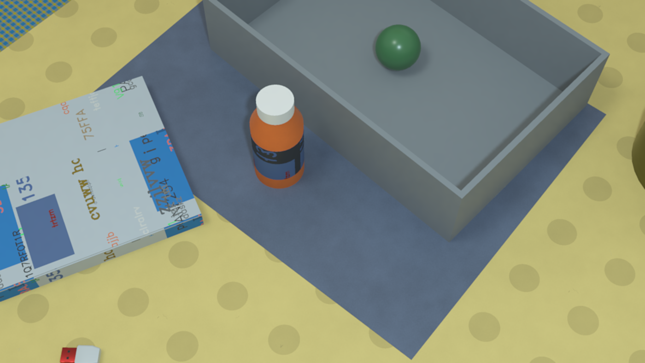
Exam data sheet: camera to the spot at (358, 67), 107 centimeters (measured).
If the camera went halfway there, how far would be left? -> 53.5 centimeters
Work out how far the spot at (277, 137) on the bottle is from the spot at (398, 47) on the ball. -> About 21.6 centimeters
